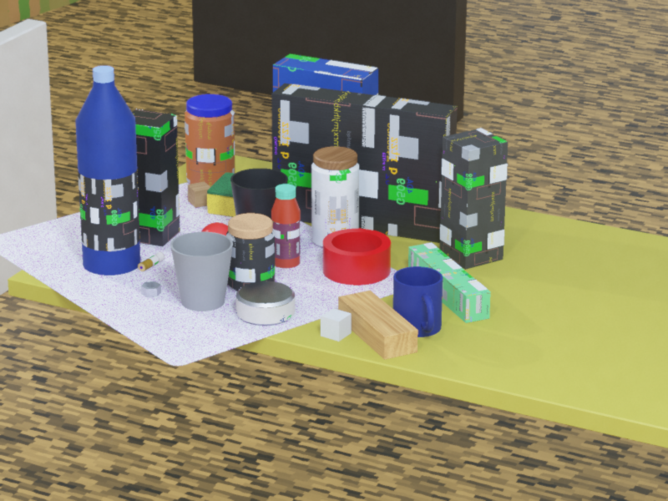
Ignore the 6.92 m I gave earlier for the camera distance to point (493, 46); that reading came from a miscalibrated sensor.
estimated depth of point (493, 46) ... 6.39 m
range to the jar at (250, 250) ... 2.98 m
